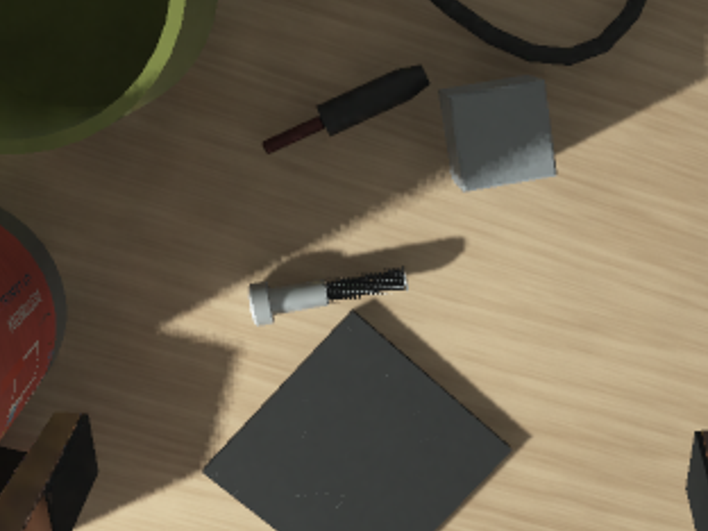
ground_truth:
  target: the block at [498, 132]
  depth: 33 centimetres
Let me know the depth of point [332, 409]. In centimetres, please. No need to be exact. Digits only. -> 37
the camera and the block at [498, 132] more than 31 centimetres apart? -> yes
